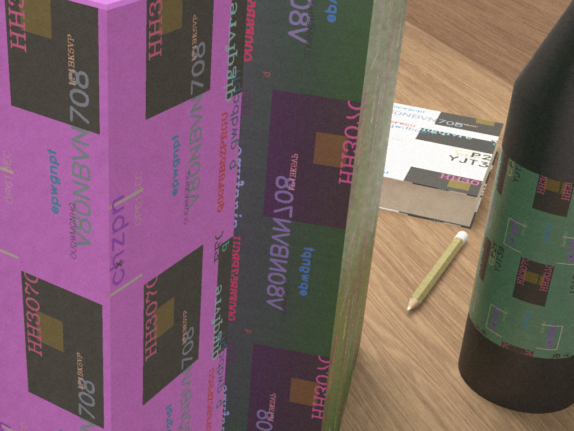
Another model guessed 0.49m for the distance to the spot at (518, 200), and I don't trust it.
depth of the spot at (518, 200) Seen from the camera, the spot at (518, 200) lies at a depth of 0.51m.
